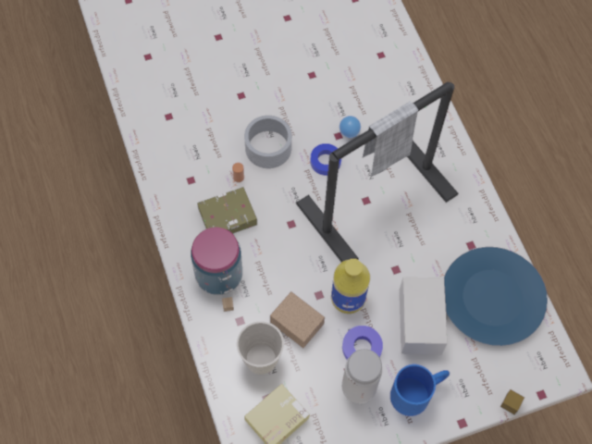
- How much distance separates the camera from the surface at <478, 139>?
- Approximately 290 centimetres
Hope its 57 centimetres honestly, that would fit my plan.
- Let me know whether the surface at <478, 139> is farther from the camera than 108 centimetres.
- Yes
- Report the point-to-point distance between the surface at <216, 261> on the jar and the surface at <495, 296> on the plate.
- Approximately 51 centimetres
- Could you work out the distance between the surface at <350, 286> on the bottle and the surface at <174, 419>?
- Approximately 105 centimetres
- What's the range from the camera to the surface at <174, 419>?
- Approximately 252 centimetres
